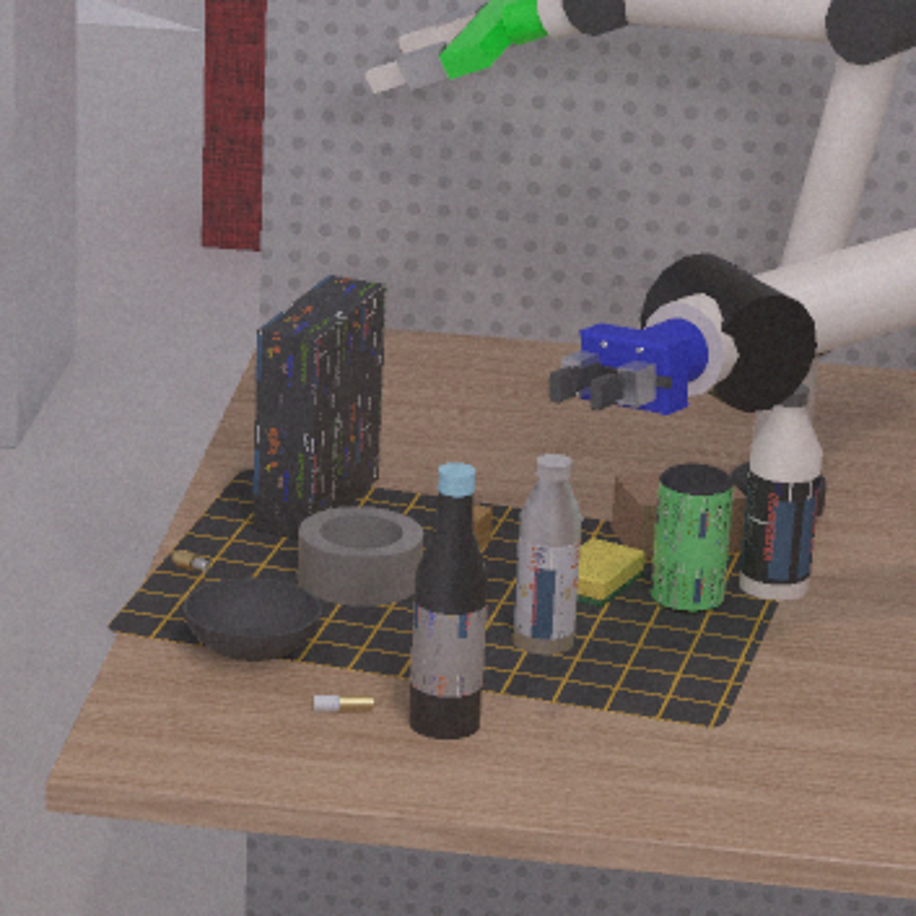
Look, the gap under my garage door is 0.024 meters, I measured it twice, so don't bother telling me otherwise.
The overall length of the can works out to 0.13 meters.
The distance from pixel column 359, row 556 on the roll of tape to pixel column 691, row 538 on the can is 0.3 meters.
